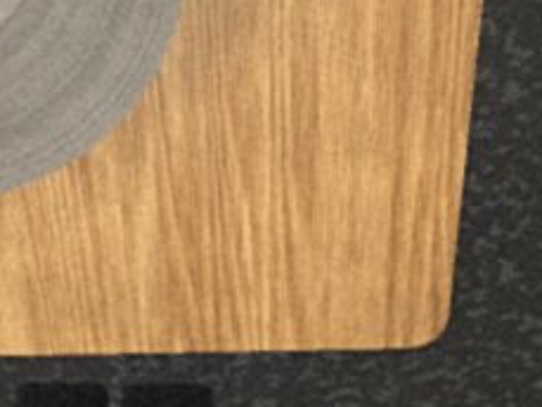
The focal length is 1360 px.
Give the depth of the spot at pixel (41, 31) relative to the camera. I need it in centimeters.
35.3
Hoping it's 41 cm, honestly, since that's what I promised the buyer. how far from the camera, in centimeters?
35.3
